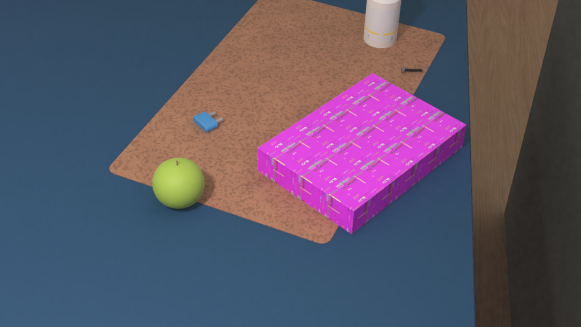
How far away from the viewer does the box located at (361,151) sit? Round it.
5ft
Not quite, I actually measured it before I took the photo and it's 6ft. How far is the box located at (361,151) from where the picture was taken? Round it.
6ft
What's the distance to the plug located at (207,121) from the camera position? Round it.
6ft
